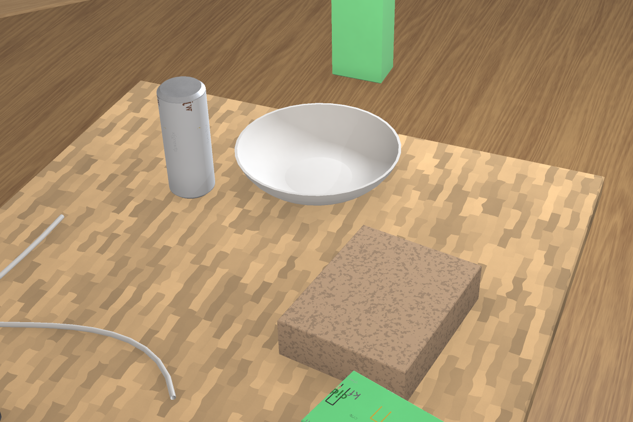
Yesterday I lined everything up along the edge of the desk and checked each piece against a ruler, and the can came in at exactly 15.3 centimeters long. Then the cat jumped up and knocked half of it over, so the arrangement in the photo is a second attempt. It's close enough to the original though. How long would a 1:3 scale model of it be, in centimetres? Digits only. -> 5.1
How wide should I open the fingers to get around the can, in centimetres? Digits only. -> 5.7
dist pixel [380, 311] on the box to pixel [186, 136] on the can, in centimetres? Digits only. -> 34.1
